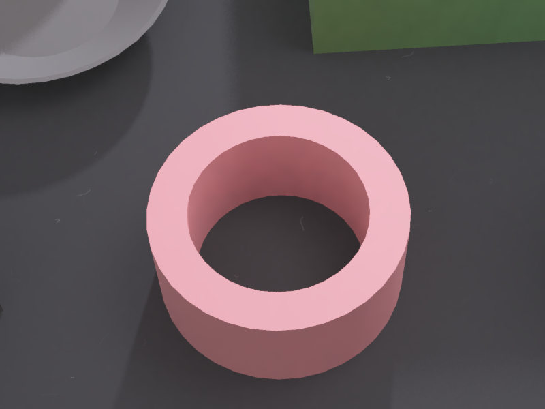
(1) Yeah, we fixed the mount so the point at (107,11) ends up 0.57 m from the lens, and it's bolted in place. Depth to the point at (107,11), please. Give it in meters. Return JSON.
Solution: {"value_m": 0.57}
